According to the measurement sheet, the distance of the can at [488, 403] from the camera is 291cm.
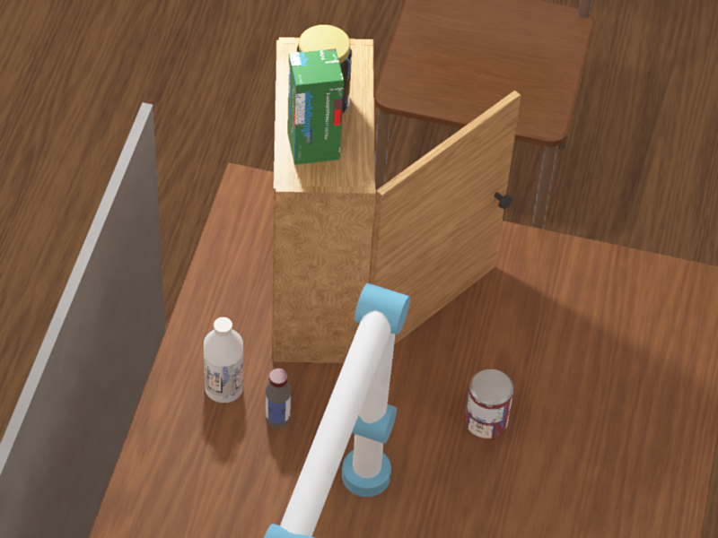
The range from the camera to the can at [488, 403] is 291cm.
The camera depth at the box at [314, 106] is 268cm.
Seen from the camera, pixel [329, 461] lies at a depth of 251cm.
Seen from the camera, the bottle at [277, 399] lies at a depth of 292cm.
